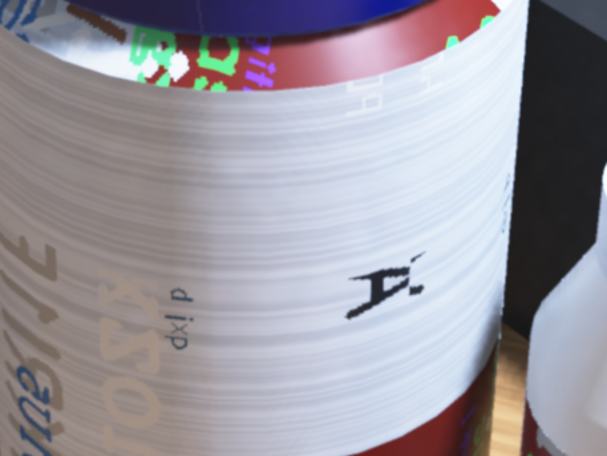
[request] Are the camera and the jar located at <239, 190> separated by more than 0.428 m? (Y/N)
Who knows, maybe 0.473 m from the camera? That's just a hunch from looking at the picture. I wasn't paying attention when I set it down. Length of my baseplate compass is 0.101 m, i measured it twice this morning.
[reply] N
